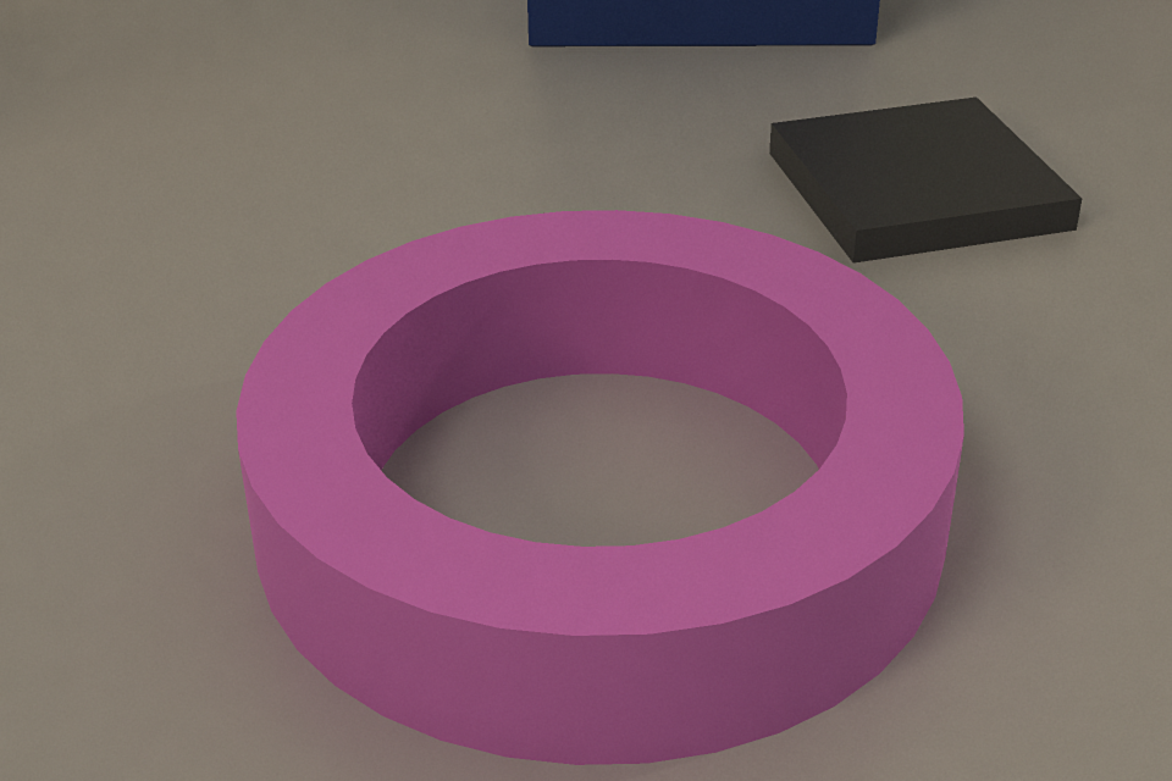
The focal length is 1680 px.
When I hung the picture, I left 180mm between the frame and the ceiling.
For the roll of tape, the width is 102mm.
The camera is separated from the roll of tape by 218mm.
